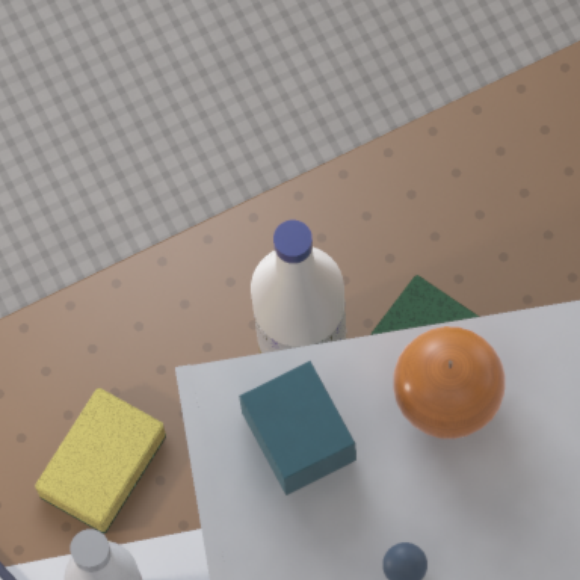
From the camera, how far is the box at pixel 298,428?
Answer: about 1.89 m
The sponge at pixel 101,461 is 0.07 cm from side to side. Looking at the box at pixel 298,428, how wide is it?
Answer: about 0.06 m
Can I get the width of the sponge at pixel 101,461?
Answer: It looks closer to 0.07 m, so I'd double-check that 0.07 cm.
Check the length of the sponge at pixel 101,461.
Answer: about 0.11 m
